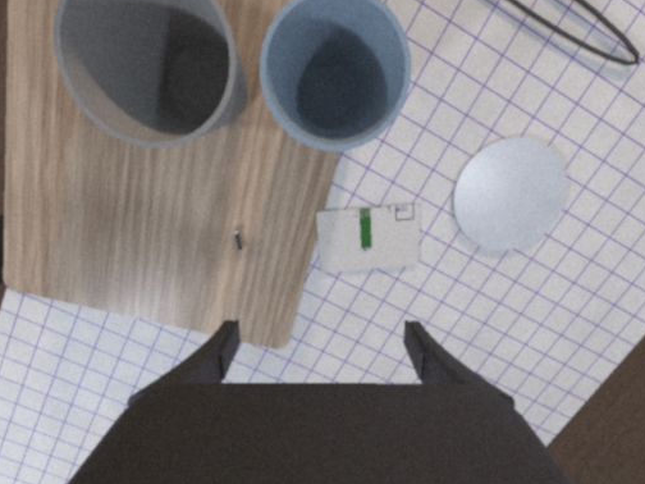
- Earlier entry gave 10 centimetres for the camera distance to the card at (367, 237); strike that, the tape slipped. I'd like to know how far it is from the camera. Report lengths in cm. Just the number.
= 29.4
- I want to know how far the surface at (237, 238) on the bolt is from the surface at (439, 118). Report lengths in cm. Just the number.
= 19
